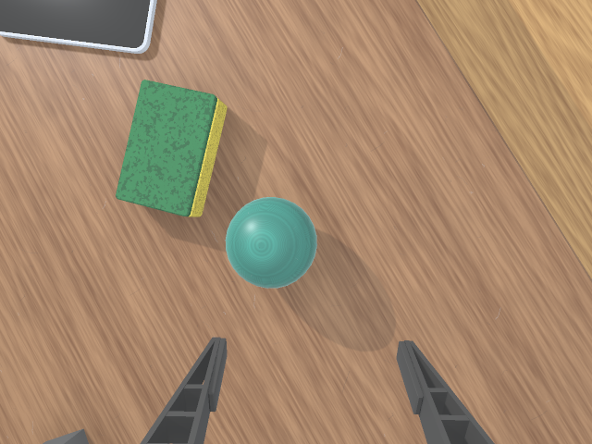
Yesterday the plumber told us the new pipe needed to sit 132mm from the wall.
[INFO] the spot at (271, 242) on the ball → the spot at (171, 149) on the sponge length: 115mm
